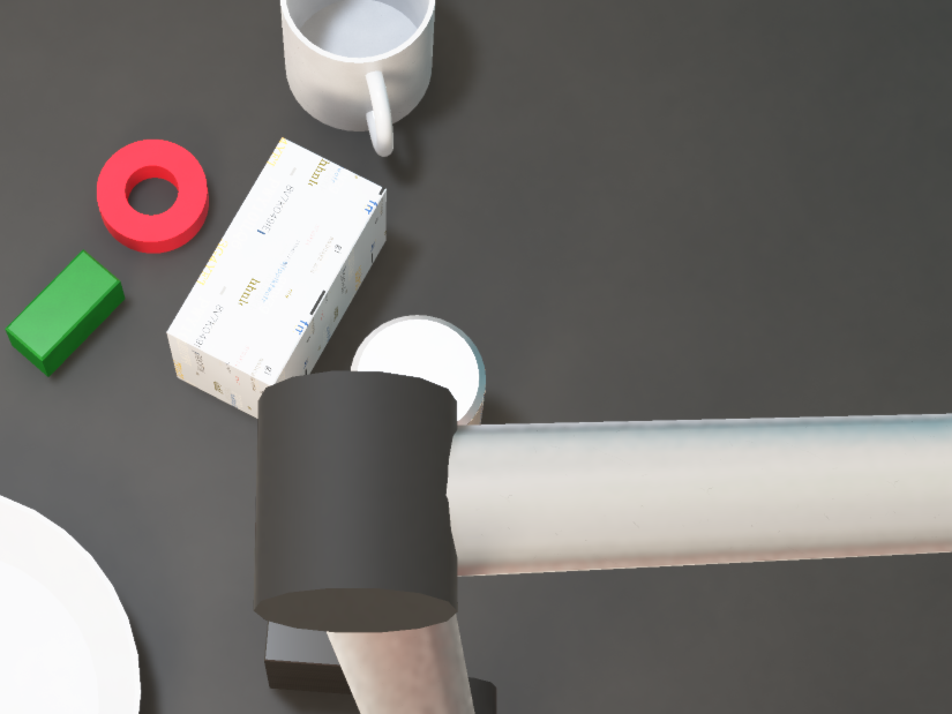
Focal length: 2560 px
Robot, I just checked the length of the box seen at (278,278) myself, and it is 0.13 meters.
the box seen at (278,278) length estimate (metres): 0.13
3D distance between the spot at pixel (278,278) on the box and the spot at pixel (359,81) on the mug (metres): 0.11
